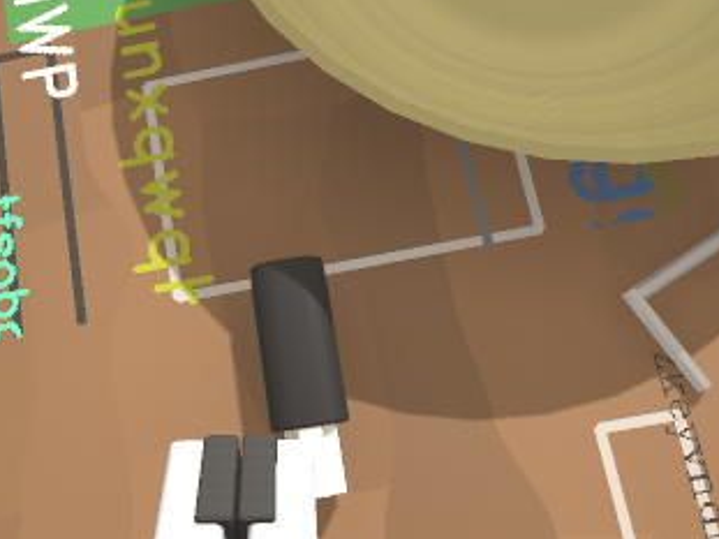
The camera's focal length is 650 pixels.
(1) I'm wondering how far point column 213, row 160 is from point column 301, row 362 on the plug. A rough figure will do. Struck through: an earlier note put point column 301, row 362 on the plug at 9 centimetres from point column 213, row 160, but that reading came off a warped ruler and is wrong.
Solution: 6 centimetres.
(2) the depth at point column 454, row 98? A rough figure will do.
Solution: 15 centimetres.
